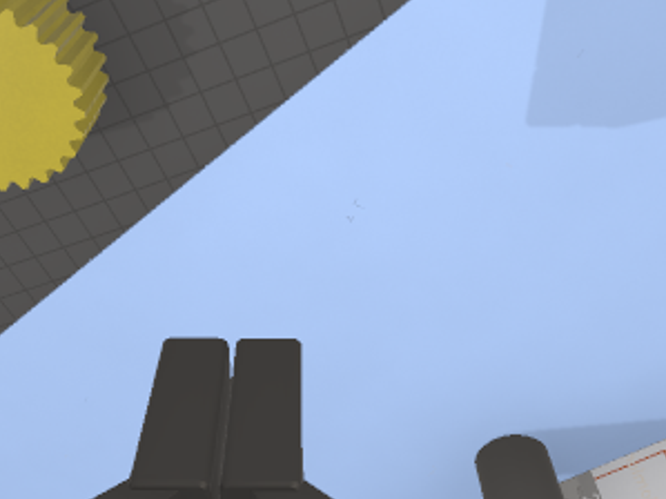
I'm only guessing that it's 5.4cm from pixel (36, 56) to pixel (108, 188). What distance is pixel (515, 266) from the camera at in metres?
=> 0.177m
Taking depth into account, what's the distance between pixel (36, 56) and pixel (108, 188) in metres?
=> 0.043m
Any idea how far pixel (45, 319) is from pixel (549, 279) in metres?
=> 0.133m
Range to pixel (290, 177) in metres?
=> 0.16m
